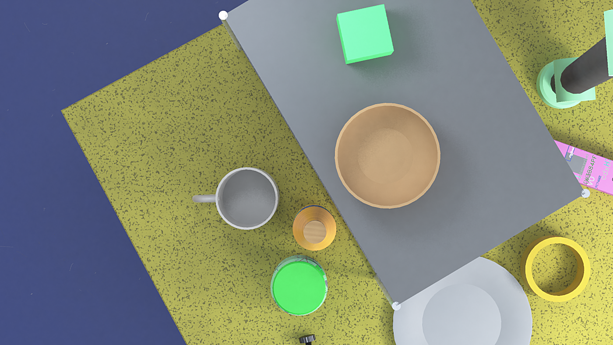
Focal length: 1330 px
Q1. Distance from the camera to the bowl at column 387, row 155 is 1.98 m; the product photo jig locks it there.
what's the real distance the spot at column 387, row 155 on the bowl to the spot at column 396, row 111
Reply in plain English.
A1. The direct distance between the spot at column 387, row 155 on the bowl and the spot at column 396, row 111 works out to 0.07 m.

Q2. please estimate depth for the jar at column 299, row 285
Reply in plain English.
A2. The jar at column 299, row 285 sits 2.39 m from the camera.

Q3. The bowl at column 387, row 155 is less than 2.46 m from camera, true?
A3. Yes

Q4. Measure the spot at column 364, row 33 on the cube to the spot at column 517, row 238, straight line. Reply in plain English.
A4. From the spot at column 364, row 33 on the cube to the spot at column 517, row 238 it is 0.75 m.

